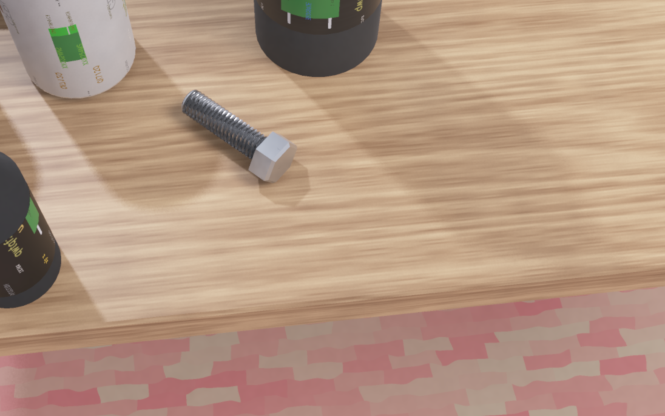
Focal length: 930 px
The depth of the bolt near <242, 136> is 51 cm.
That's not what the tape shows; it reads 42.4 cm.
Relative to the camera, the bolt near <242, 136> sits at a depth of 42.4 cm.
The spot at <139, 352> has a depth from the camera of 107.4 cm.
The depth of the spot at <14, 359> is 106.5 cm.
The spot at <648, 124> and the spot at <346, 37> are 15.3 cm apart.
